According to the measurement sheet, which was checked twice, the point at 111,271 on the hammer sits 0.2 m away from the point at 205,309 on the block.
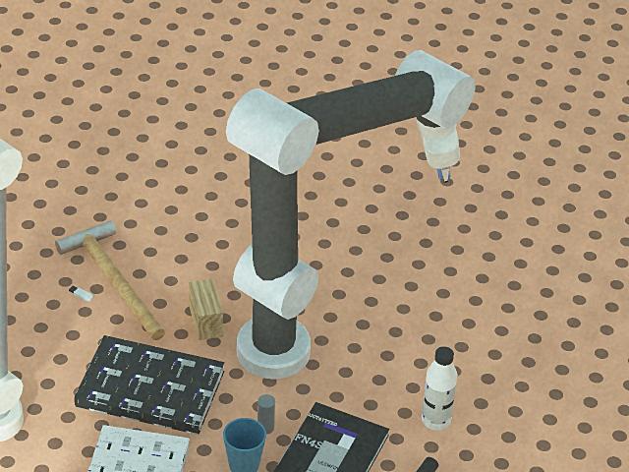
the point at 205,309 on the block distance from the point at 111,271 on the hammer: 0.2 m
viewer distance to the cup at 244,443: 2.8 m
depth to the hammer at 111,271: 3.1 m
